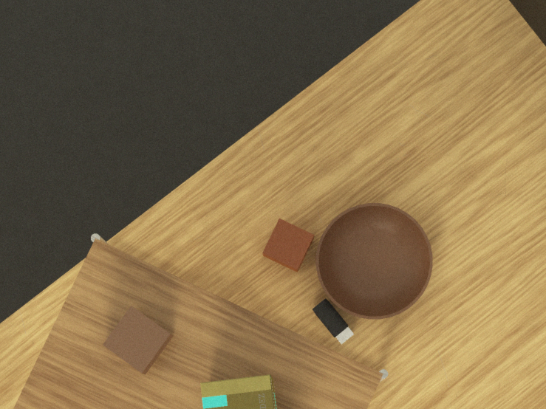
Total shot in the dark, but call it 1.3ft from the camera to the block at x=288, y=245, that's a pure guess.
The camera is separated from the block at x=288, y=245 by 7.5ft.
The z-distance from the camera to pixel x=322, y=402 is 7ft.
